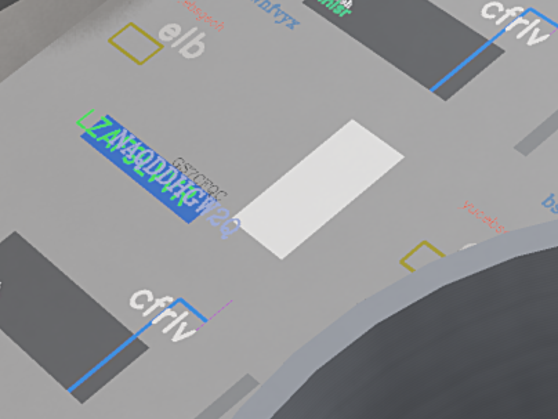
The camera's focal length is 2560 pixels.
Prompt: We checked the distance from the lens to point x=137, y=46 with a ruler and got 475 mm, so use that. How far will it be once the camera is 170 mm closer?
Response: 305 mm

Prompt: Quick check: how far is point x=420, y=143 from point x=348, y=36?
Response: about 31 mm

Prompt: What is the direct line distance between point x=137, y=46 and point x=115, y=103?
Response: about 14 mm

